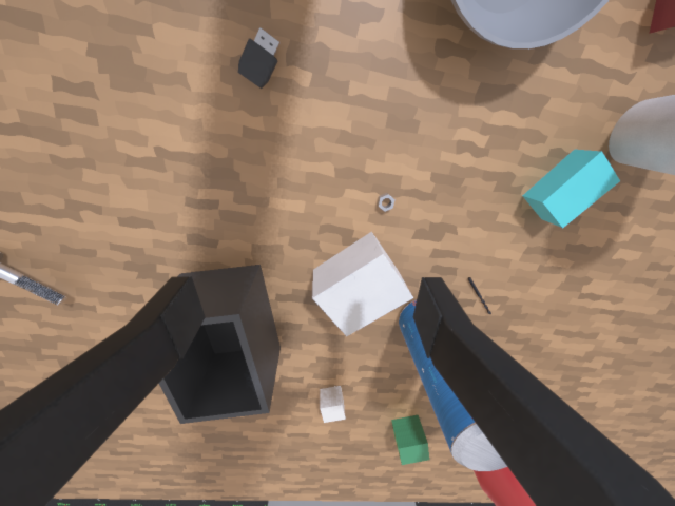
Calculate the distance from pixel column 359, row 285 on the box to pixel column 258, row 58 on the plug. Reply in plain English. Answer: Measured in 3D, the distance from pixel column 359, row 285 on the box to pixel column 258, row 58 on the plug is 6.7 inches.
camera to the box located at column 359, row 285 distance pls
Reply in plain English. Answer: The scene depth at the box located at column 359, row 285 is 8.3 inches.
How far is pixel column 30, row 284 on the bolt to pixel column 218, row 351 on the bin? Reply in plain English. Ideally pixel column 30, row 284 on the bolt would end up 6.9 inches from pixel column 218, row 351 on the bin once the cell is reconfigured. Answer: The 3D distance between pixel column 30, row 284 on the bolt and pixel column 218, row 351 on the bin comes to 6.6 inches.
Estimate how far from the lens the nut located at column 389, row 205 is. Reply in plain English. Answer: The range from the camera to the nut located at column 389, row 205 is 9.2 inches.
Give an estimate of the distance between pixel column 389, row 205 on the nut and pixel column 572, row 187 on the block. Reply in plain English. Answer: The 3D distance between pixel column 389, row 205 on the nut and pixel column 572, row 187 on the block comes to 5.6 inches.
